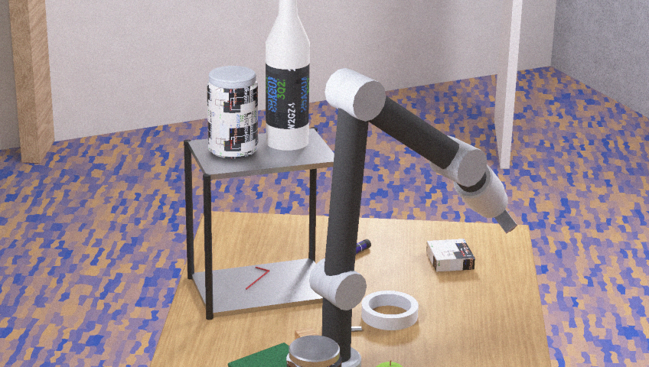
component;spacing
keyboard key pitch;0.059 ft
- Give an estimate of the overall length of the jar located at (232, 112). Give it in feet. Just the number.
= 0.5
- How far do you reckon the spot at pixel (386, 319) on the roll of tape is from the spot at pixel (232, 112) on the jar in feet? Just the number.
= 1.5
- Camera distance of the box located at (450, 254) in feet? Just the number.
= 8.5
